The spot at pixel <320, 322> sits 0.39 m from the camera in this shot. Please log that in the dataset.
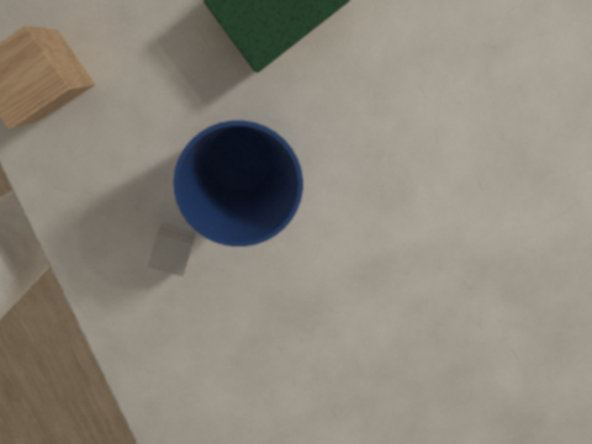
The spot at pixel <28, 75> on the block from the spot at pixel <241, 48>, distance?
0.112 m
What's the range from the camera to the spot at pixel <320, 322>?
0.39 m
